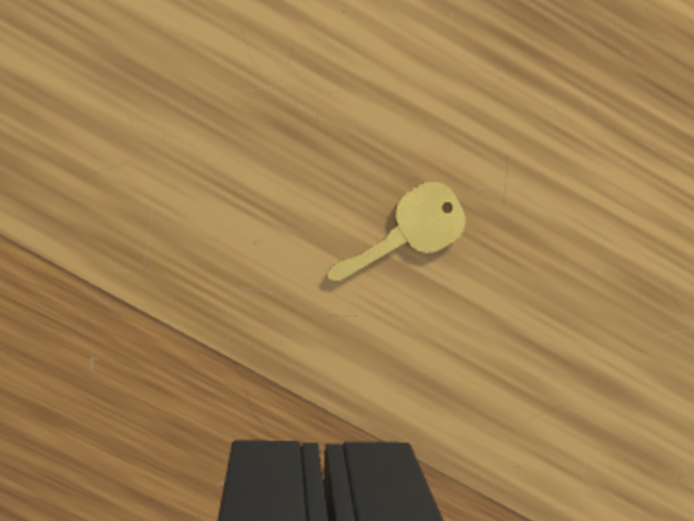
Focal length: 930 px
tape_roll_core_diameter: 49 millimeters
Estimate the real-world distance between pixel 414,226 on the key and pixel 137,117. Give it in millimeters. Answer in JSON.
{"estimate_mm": 101}

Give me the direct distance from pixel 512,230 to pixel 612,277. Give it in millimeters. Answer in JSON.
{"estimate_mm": 41}

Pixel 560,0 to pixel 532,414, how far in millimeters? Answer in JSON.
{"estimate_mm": 146}

